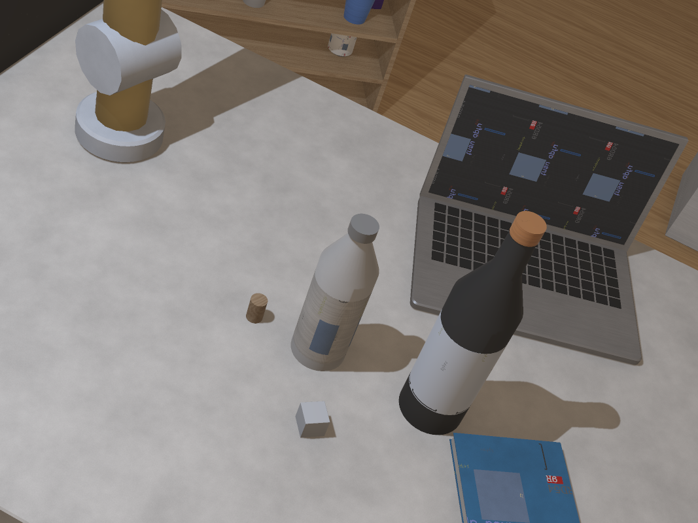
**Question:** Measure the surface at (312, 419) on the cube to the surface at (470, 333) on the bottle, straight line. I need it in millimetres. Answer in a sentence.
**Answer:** Taking depth into account, the surface at (312, 419) on the cube and the surface at (470, 333) on the bottle are 195 mm apart.

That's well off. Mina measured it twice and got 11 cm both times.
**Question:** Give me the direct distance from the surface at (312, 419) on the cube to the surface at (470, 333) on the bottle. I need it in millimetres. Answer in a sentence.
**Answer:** The Euclidean distance from the surface at (312, 419) on the cube to the surface at (470, 333) on the bottle measures 110 mm.

